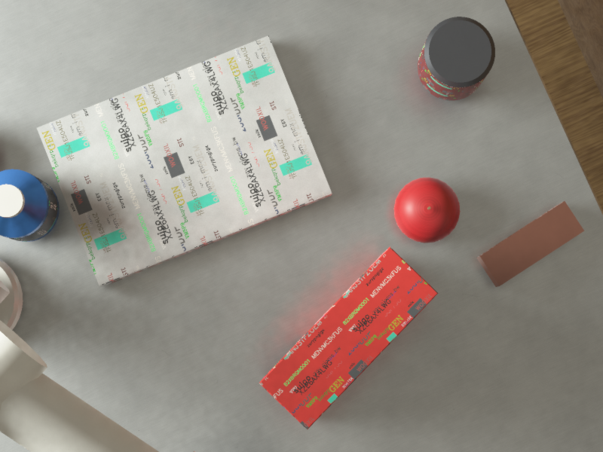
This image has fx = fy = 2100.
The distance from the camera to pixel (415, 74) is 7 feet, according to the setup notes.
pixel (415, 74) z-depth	7 feet.
